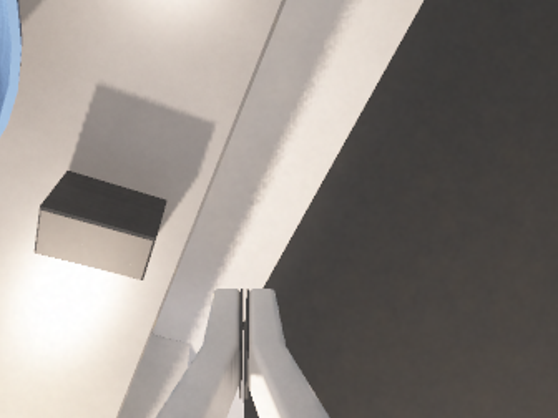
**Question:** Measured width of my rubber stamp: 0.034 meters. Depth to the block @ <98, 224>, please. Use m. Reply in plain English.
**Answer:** 0.182 meters from the camera.

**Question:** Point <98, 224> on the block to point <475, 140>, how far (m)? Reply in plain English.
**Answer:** I'd say 0.537 meters.

